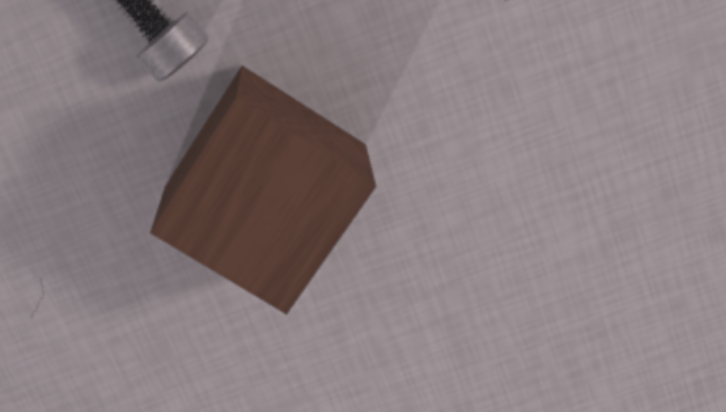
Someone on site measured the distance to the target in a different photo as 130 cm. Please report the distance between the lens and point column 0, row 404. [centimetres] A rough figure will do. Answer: 30 cm
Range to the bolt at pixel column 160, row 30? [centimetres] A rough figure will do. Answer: 26 cm
